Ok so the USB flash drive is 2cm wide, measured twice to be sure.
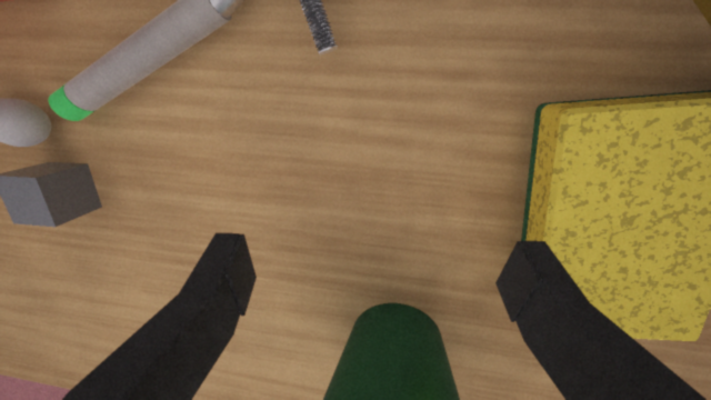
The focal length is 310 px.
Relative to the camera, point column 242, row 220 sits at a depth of 20cm.
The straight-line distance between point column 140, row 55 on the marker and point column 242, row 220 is 10cm.
